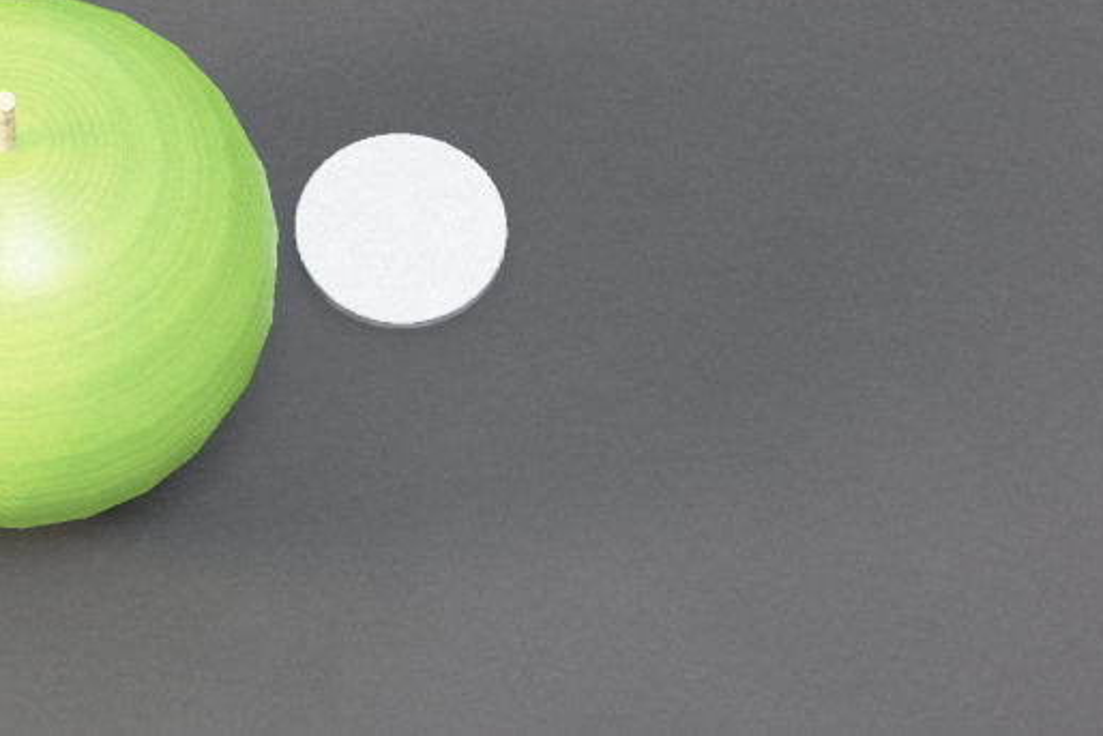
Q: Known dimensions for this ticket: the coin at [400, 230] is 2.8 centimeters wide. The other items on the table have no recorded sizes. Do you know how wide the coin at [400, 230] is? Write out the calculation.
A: Actual size ≈ 2.8 cm (your figure)
Answer: 2.8 cm
